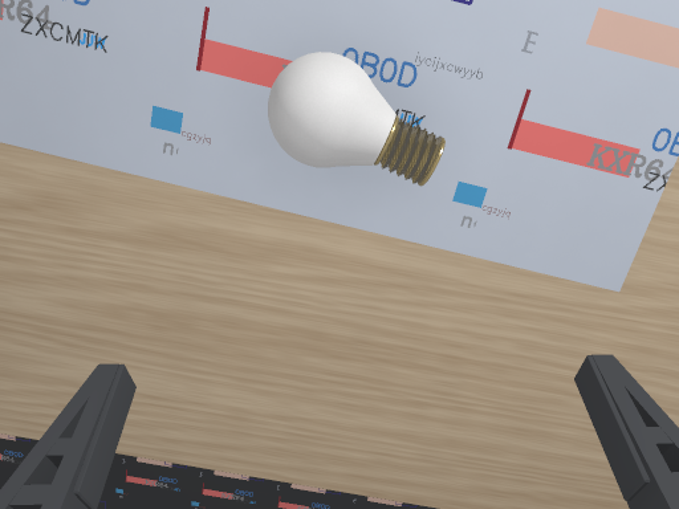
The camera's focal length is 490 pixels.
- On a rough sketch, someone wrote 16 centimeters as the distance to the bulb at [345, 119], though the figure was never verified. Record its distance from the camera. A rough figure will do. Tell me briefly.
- Approximately 21 centimeters.
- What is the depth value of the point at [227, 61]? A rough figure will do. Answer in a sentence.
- The camera is 25 centimeters from the point at [227, 61].
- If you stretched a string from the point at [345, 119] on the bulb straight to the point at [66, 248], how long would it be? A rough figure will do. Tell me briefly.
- Straight line: 18 centimeters.
